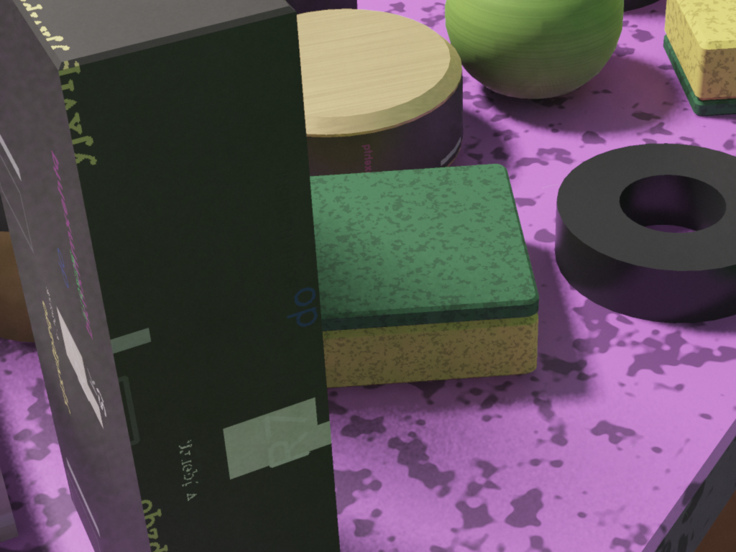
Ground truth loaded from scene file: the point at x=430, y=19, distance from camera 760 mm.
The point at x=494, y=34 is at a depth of 645 mm.
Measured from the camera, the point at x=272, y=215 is 303 mm away.
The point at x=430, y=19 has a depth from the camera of 760 mm.
